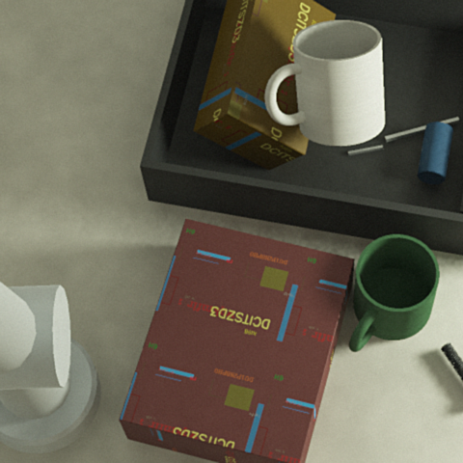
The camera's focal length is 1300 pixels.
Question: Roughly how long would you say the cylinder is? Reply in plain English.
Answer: The true length of the cylinder, not its pixel size, is 62 mm.

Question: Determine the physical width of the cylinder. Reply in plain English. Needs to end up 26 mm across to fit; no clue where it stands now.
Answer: In reality, the cylinder is 27 mm wide.

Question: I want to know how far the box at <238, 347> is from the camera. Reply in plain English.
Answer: The box at <238, 347> sits 1167 mm from the camera.

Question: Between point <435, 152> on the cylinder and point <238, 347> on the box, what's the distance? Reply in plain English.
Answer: Straight-line distance, point <435, 152> on the cylinder to point <238, 347> on the box: 288 mm.

